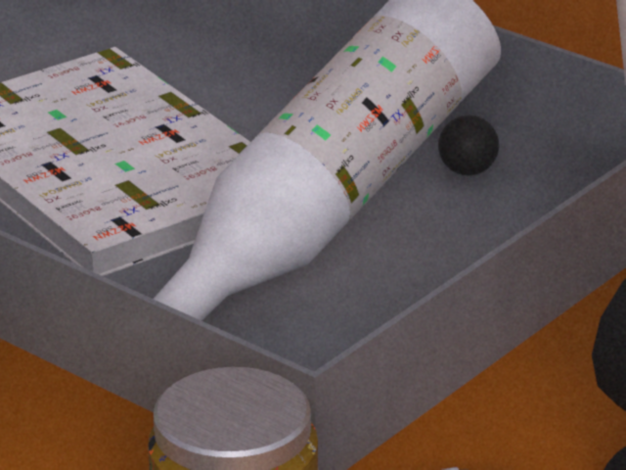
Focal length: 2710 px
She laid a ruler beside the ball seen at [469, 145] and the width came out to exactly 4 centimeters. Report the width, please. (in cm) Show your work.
Real size ≈ 4.0 cm (given)
Answer: 4.0 cm
